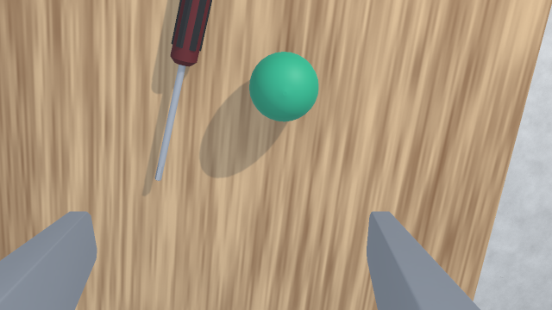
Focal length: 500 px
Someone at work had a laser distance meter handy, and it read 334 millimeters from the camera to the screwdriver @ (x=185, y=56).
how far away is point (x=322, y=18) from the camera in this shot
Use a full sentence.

Measured from the camera, point (x=322, y=18) is 346 millimeters away.

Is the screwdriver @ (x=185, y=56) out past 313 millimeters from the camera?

yes

